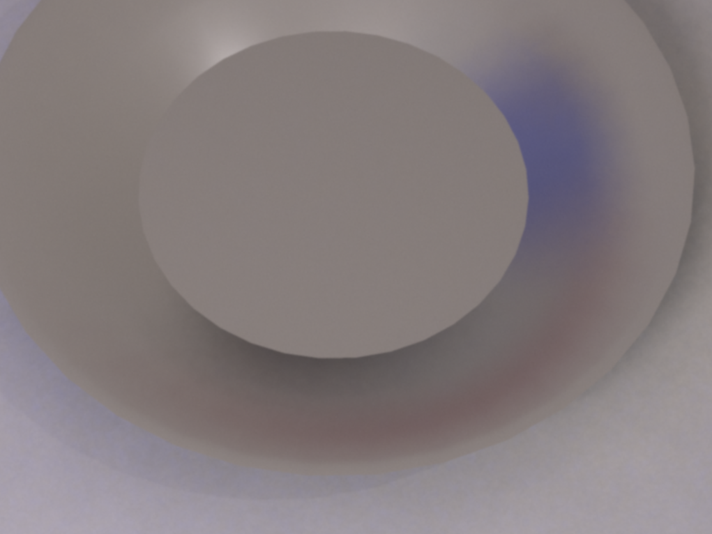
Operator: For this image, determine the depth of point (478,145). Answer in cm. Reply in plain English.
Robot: 41.4 cm or so.
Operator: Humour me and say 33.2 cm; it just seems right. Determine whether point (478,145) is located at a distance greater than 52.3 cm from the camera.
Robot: No.
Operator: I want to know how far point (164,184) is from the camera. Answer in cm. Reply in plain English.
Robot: Its depth is about 40.8 cm.
